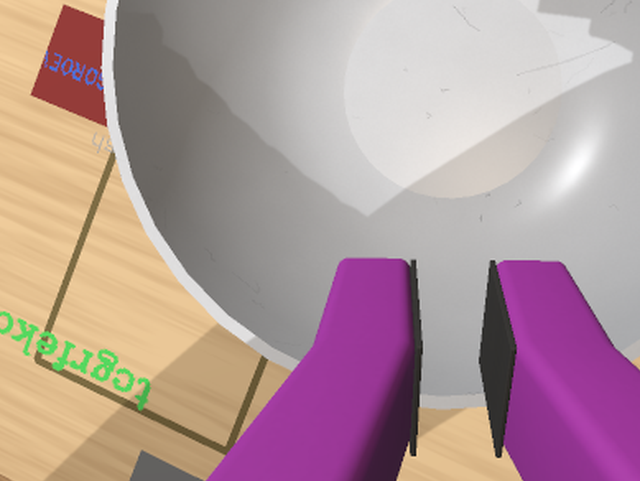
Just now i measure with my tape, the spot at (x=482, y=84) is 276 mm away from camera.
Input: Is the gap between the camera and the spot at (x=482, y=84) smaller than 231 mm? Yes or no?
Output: No
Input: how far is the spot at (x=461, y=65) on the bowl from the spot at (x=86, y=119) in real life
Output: About 160 mm
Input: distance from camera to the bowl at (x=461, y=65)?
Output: About 278 mm
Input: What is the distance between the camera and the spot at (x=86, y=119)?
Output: About 321 mm
